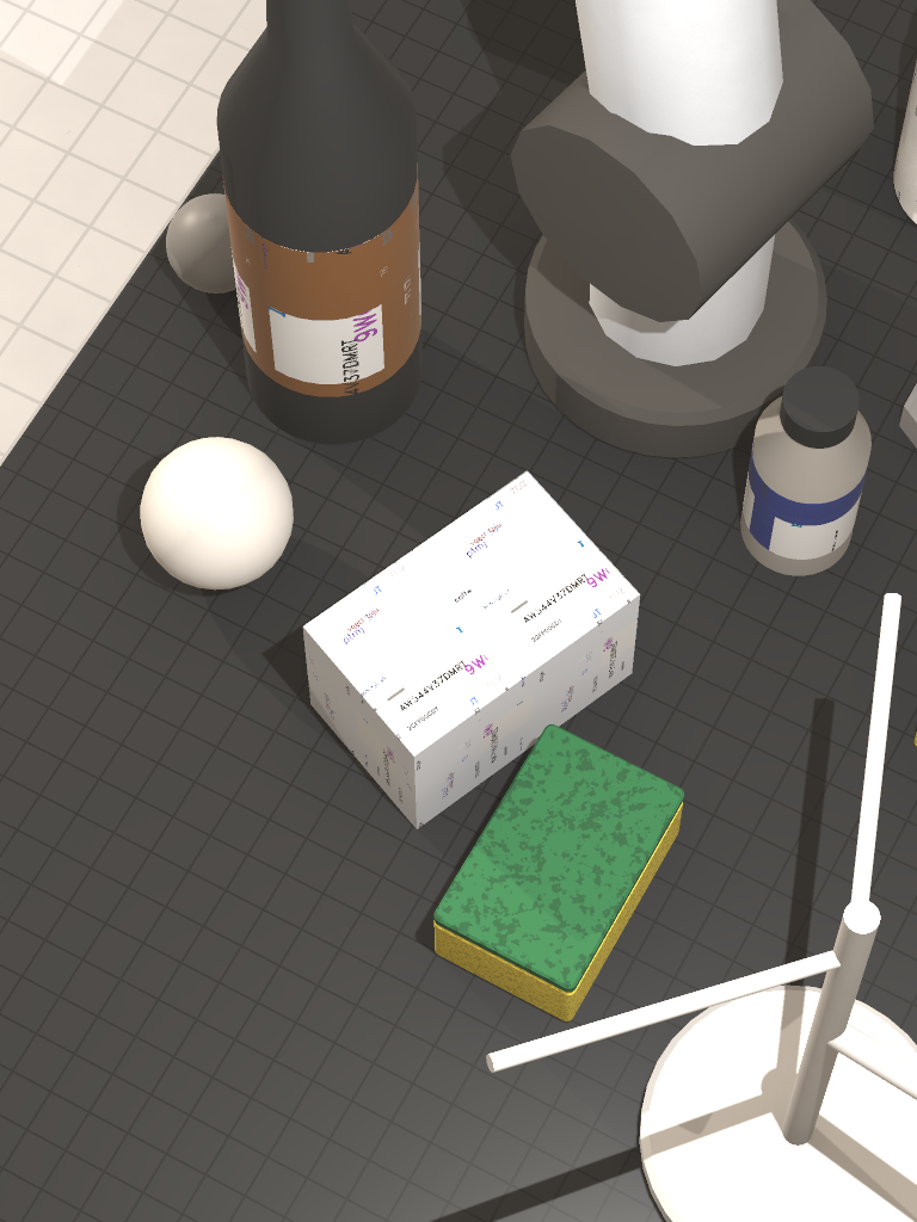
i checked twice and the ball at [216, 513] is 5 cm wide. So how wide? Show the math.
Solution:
Actual size = 5.0 cm (from the question)
Answer: 5.0 cm
